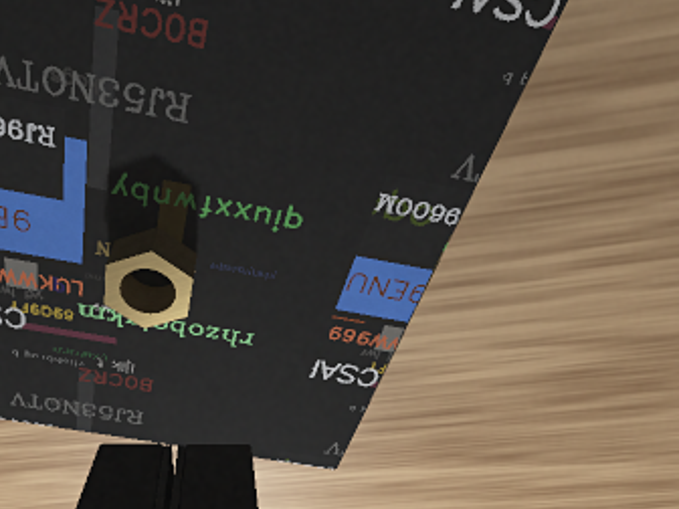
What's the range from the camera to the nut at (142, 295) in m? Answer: 0.186 meters
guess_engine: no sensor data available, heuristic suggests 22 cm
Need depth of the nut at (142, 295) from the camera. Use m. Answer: 0.186 meters
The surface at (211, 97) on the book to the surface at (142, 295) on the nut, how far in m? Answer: 0.066 meters
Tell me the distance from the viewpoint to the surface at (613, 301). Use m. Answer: 0.261 meters
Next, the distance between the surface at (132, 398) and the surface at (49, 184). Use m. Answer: 0.091 meters
